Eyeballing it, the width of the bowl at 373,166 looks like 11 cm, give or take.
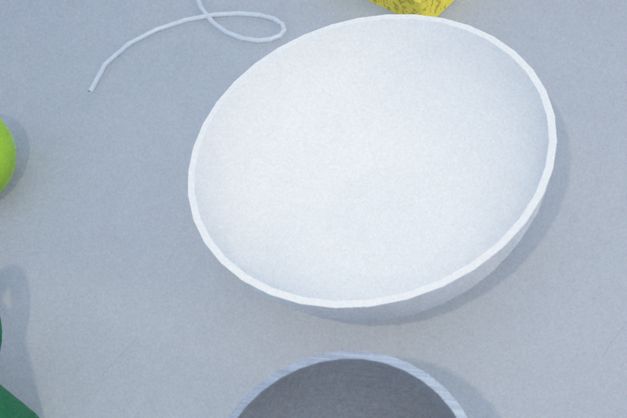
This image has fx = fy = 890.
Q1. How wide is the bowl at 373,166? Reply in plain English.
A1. It measures about 15.5 cm.

